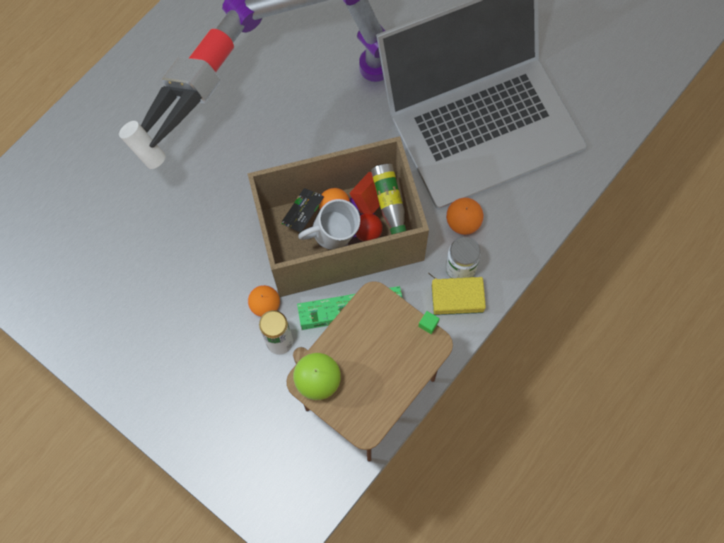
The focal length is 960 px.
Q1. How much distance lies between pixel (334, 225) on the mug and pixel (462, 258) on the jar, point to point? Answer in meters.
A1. 0.25 m

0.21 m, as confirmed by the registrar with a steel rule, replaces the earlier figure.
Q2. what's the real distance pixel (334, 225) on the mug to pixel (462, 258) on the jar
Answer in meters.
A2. 0.21 m

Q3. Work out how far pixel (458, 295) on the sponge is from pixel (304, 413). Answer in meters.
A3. 0.31 m

